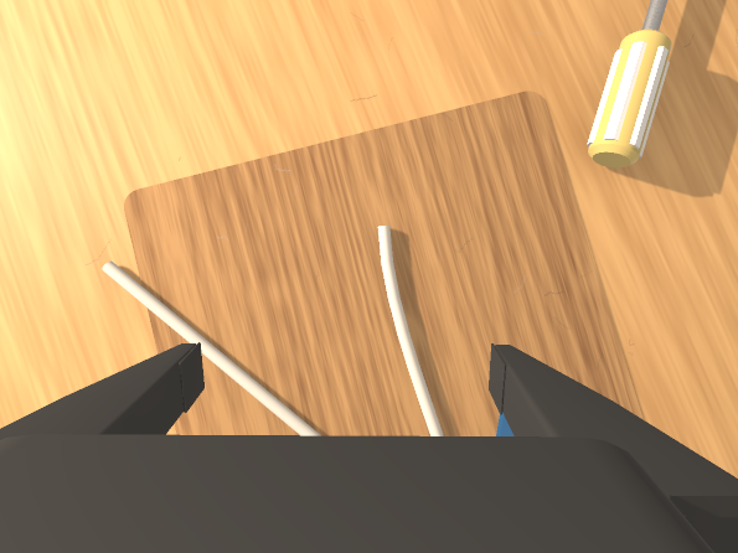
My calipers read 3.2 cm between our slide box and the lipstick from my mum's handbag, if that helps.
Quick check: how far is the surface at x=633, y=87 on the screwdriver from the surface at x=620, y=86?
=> 0.6 cm
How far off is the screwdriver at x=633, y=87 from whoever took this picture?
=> 22.4 cm
